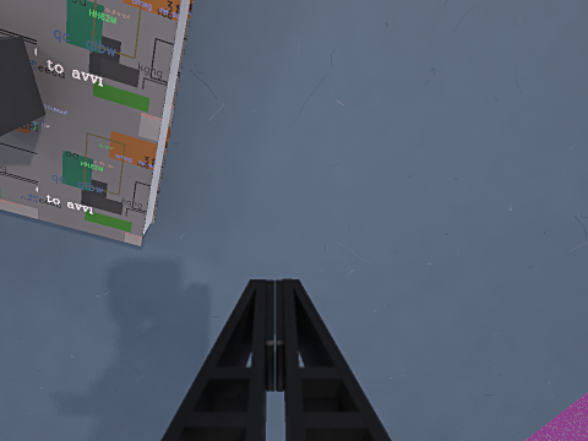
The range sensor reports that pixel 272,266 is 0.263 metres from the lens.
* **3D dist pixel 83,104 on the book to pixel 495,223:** 0.249 metres.
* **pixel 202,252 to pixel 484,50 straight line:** 0.201 metres.
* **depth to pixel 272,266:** 0.263 metres.
